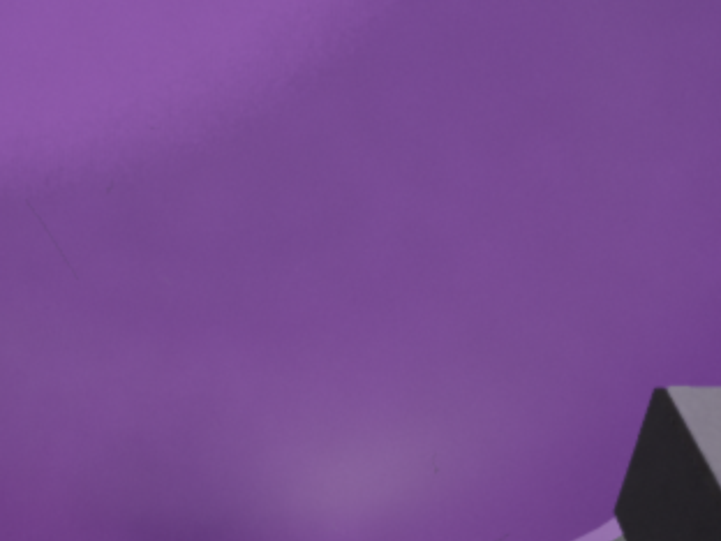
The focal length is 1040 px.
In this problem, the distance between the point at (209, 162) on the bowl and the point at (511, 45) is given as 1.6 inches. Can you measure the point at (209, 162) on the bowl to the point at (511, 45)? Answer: 1.6 inches
